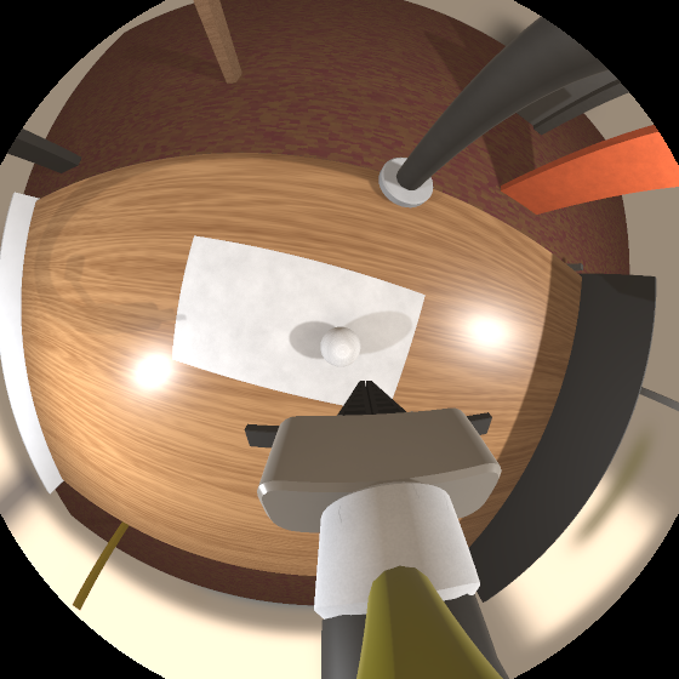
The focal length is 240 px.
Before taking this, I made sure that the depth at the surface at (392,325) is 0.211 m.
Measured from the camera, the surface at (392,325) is 0.211 m away.
